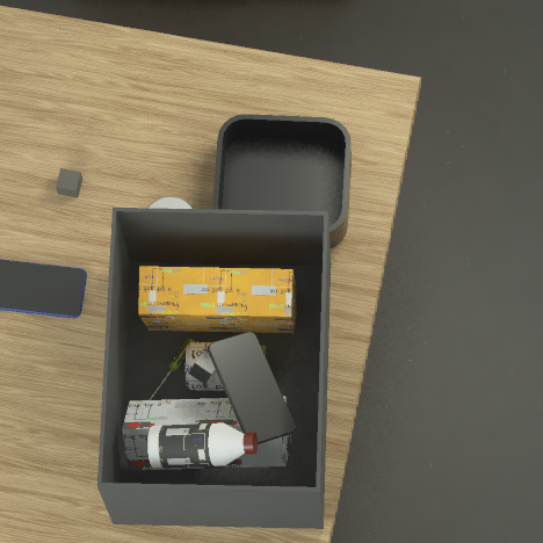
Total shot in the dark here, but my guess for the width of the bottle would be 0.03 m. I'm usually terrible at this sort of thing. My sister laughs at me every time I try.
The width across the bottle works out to 0.06 m.
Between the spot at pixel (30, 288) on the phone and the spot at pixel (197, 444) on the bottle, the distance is 0.44 m.
